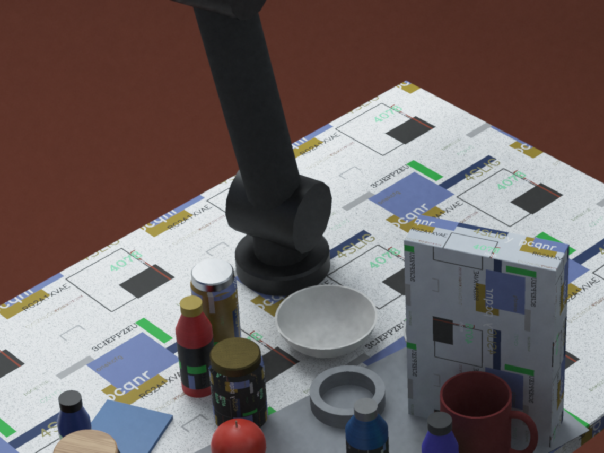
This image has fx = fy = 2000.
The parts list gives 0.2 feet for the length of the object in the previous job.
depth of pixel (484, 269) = 8.1 feet.
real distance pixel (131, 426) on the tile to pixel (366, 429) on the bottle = 1.2 feet.
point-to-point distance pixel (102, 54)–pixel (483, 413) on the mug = 9.4 feet.
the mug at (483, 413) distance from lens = 8.5 feet.
